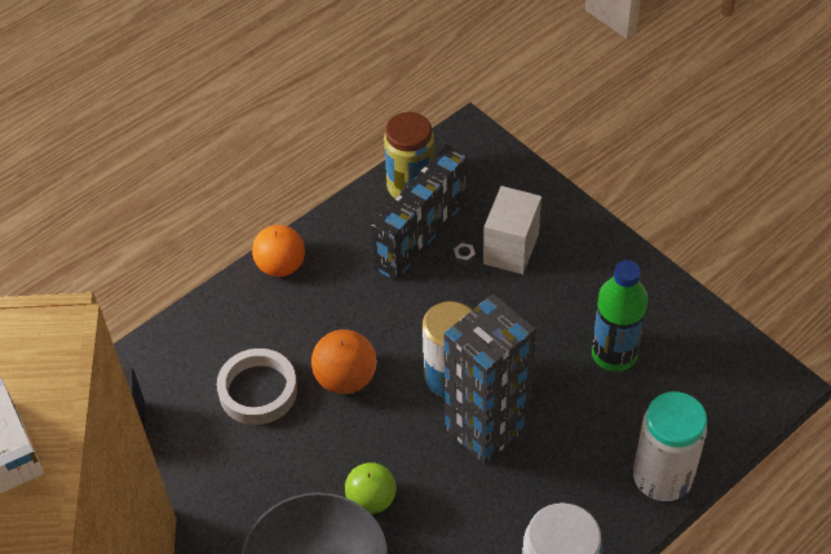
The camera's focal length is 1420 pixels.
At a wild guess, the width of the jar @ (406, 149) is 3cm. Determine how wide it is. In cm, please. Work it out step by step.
Depth ≈ 187.8 cm
Endpoints: (385, 155), (433, 155)
Apparent size = 433 - 385 = 48 px
Actual size = depth · apparent size / focal length = 187.8 · 48 / 1420 = 6.3 cm
